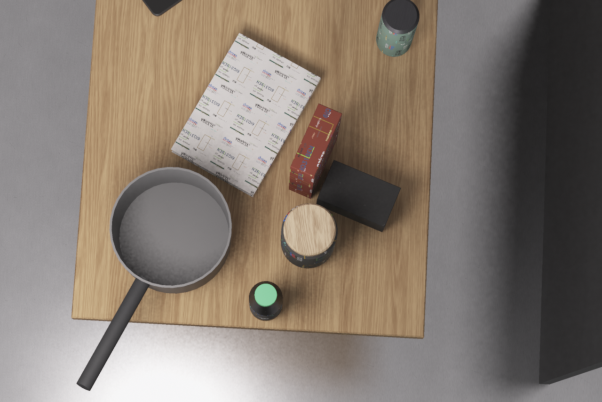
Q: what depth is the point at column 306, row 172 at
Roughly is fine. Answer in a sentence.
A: The point at column 306, row 172 has a depth from the camera of 2.2 metres.
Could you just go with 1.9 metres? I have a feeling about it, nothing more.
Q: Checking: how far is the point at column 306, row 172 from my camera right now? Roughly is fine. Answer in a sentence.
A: The depth at the point at column 306, row 172 is 2.2 metres.
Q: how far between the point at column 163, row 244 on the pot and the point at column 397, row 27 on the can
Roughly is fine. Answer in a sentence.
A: A string stretched from the point at column 163, row 244 on the pot to the point at column 397, row 27 on the can would measure 0.5 metres.
